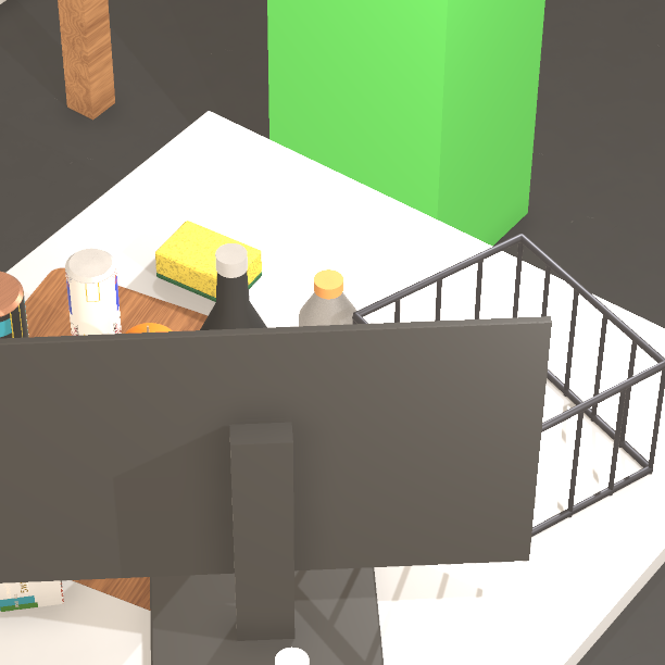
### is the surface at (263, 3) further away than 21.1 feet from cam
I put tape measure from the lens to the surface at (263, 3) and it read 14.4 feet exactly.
nope

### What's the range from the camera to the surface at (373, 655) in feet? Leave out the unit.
7.5

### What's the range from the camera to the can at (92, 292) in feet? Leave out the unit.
8.2

